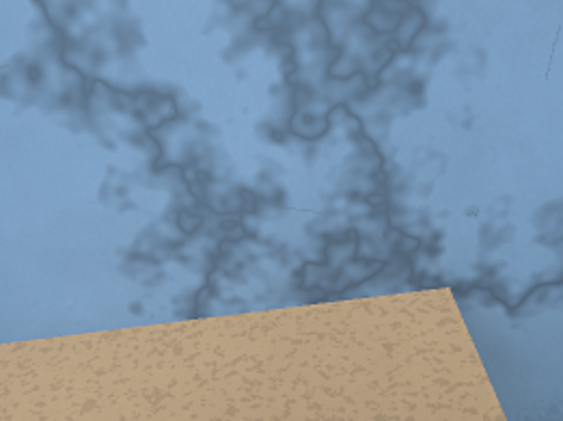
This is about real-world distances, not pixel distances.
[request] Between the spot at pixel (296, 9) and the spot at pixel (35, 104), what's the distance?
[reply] 8.6 centimeters
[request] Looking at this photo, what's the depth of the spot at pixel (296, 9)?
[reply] 21 centimeters
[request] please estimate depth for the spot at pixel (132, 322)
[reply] 25.7 centimeters
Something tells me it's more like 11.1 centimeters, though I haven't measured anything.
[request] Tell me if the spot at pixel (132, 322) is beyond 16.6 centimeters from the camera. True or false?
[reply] true
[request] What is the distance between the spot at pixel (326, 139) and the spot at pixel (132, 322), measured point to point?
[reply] 9.9 centimeters
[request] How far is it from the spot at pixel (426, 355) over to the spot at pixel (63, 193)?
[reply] 12.9 centimeters
